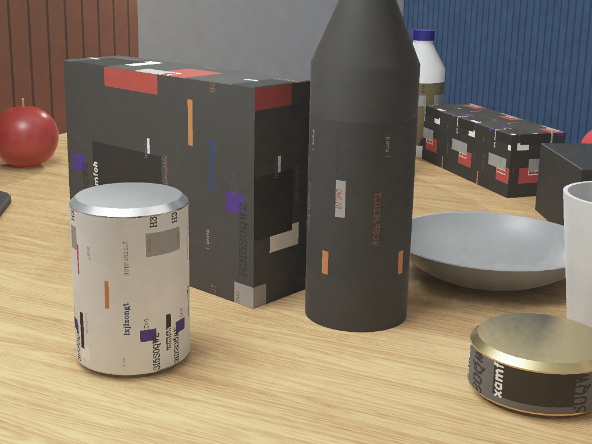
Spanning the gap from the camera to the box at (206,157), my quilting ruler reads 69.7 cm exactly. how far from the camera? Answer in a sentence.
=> I'll go with the given 69.7 cm.
